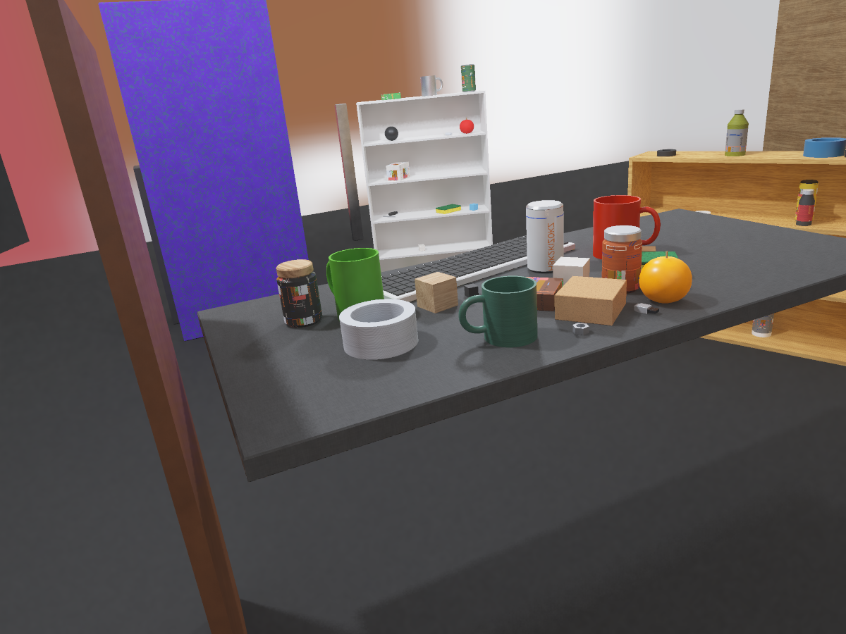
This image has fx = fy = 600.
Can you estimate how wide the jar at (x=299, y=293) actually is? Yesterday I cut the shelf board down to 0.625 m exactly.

Around 0.059 m.

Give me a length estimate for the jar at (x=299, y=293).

Around 0.104 m.

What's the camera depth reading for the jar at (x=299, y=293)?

Around 0.918 m.

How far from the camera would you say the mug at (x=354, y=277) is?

Around 0.907 m.

